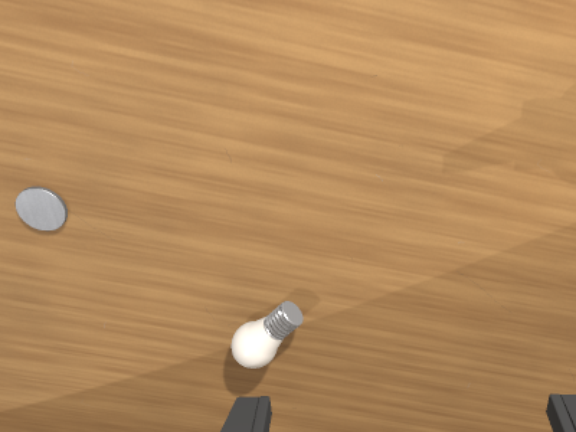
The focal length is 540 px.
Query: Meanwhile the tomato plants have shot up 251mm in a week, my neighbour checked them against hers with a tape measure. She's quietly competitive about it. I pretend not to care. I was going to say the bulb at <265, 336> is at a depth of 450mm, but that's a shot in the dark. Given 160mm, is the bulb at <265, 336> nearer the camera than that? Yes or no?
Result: No
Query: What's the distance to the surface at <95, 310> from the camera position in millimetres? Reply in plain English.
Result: The depth is 249mm.
